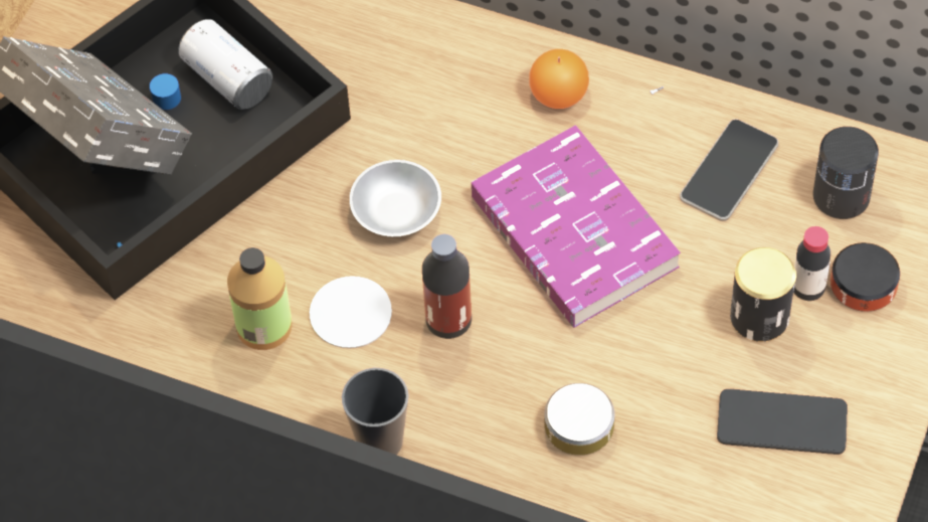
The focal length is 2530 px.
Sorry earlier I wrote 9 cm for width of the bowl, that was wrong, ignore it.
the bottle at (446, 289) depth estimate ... 305 cm
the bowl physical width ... 12 cm
